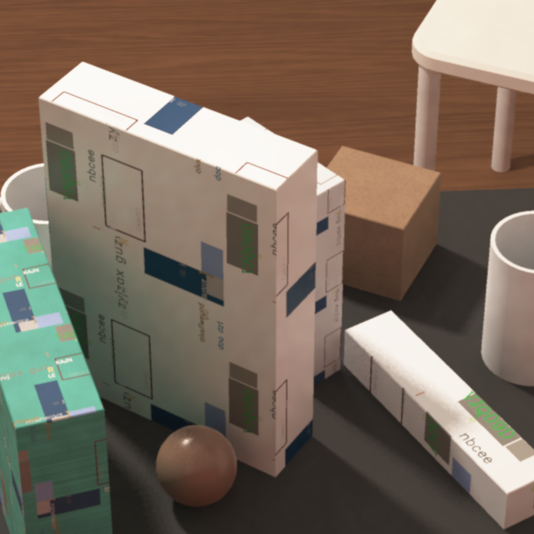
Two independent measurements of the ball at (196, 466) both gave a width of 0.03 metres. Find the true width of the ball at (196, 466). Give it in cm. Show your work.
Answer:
True size = 3.0 cm, as given
There's nothing to calculate: the width is 3.0 cm.
